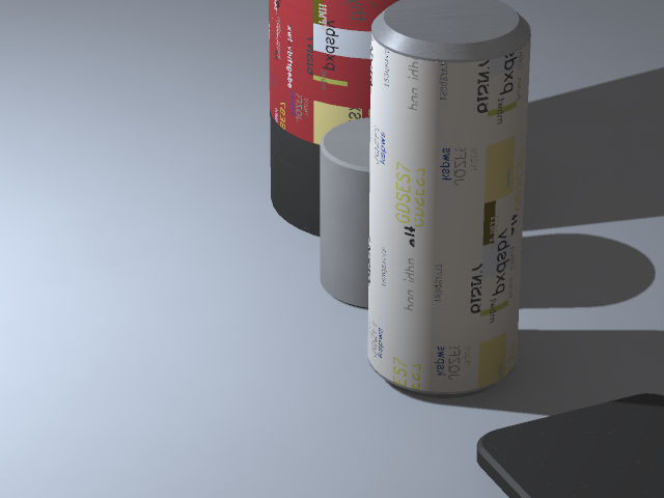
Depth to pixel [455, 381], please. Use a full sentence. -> The depth of pixel [455, 381] is 842 mm.
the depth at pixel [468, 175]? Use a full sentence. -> Pixel [468, 175] has a depth from the camera of 806 mm.
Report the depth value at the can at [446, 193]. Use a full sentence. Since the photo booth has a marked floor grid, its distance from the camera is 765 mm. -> Seen from the camera, the can at [446, 193] lies at a depth of 765 mm.
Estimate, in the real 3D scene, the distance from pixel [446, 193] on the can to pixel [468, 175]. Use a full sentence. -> Taking depth into account, pixel [446, 193] on the can and pixel [468, 175] are 9 mm apart.
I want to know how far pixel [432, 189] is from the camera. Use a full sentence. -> The distance from the camera to pixel [432, 189] is 765 mm.
